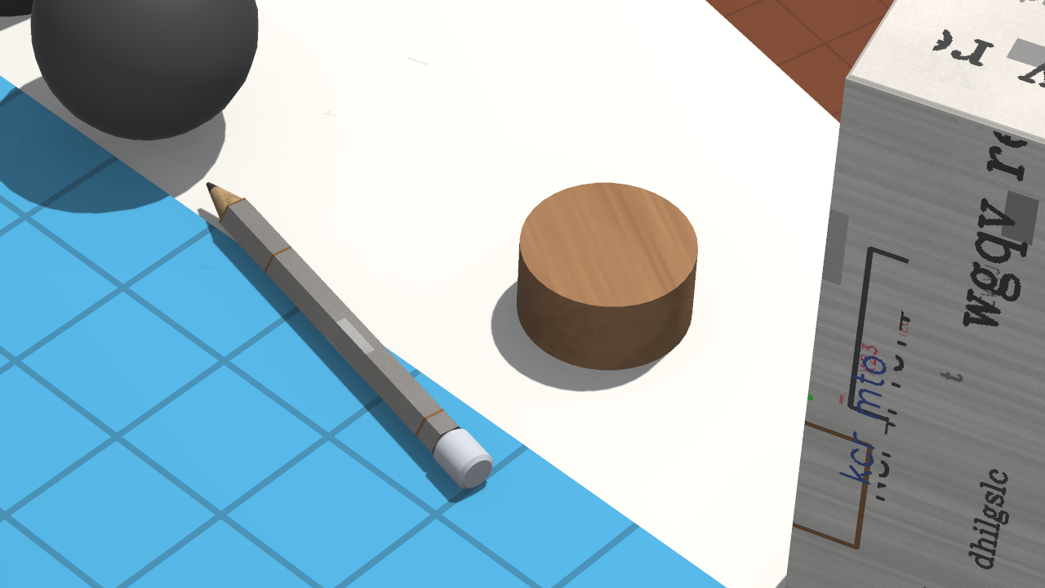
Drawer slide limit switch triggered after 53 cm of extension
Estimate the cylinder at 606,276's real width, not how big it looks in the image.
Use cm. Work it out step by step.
Distance: about 102.5 cm
Edge pixels: (518, 272), (695, 280)
Span in pixels = sqrt((695 - 518)^2 + (280 - 272)^2) = 177 px
Focal length: about 4270 px
Physical span = distance * span in pixels / focal length = 102.5 * 177 / 4270 = 4.2 cm
